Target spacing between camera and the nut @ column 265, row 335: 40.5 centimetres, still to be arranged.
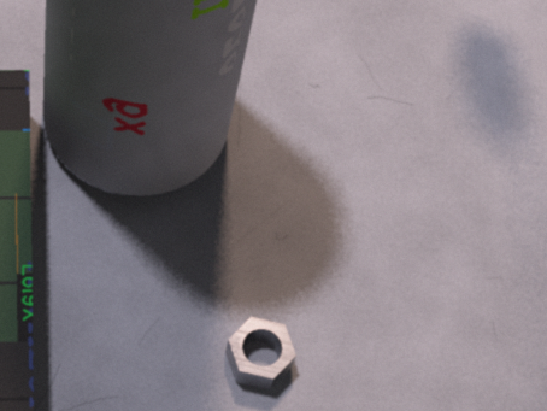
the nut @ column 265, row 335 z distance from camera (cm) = 45.3
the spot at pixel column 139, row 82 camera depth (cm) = 41.4
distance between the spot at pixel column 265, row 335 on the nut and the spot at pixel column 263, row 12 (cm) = 10.7
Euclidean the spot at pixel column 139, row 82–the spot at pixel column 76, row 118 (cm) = 3.4
